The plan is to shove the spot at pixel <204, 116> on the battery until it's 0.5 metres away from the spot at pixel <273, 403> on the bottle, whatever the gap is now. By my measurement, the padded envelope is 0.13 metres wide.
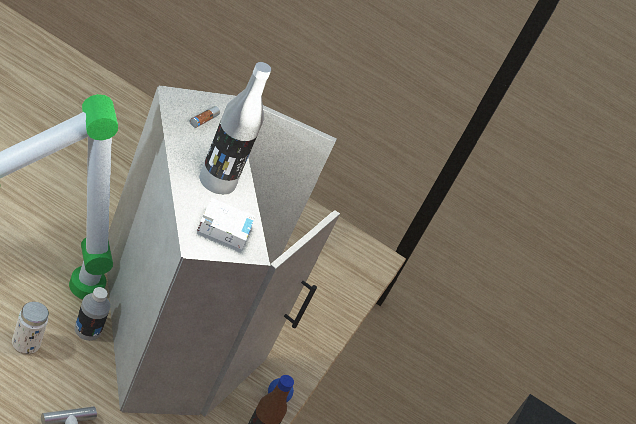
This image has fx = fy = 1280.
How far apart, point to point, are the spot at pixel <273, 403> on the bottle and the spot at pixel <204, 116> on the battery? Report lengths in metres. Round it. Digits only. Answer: 0.6
